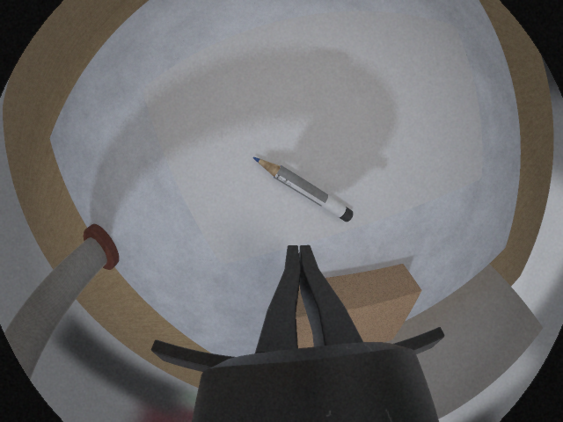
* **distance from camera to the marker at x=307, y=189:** 17.9 cm
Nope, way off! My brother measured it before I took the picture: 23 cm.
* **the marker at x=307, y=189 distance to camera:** 23 cm
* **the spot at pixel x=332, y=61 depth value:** 17.7 cm
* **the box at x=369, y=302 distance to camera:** 24.7 cm
